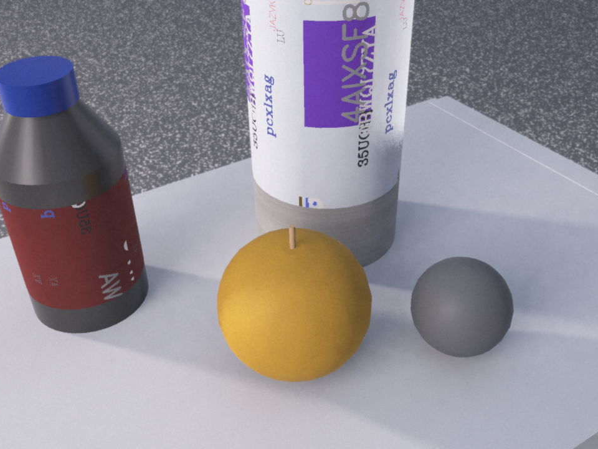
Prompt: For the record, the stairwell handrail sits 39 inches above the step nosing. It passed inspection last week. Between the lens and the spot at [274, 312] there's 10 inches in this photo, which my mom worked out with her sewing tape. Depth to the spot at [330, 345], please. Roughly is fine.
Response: 10 inches

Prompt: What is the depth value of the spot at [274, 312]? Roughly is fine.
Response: 10 inches

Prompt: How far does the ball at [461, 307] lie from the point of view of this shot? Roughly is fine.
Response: 11 inches

